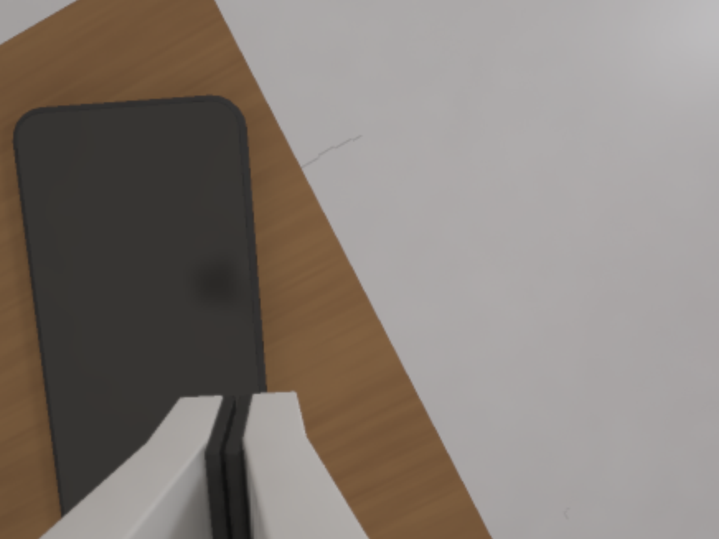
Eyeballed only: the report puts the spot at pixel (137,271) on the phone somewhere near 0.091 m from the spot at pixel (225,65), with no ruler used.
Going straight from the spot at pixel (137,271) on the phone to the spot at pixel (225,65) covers 0.067 m.
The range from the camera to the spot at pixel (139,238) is 0.209 m.
